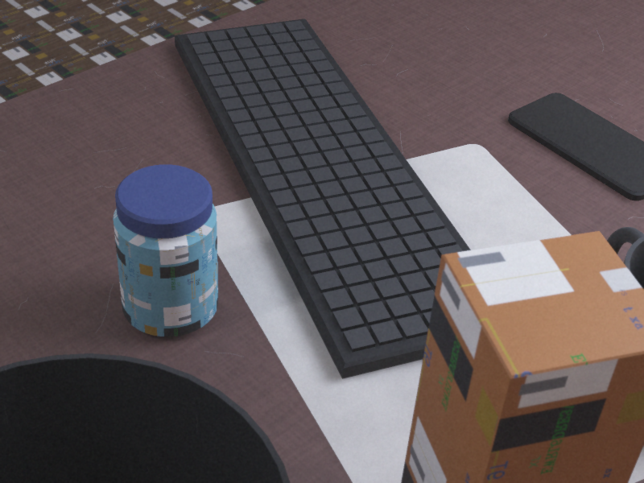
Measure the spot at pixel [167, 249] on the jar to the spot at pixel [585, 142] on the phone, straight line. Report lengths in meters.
0.408 m.
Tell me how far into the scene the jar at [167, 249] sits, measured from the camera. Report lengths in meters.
0.602 m.
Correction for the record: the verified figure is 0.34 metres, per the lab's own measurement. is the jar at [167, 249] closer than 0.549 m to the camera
Yes.
